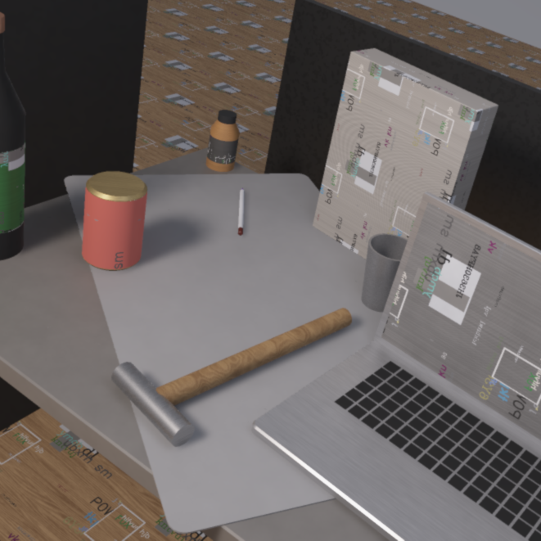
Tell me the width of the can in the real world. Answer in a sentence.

The width of the can is 0.072m.

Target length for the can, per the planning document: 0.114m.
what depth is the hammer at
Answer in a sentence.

The z-distance from the camera to the hammer is 0.848m.

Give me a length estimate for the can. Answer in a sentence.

The span of the can along its longest direction is 0.125m.

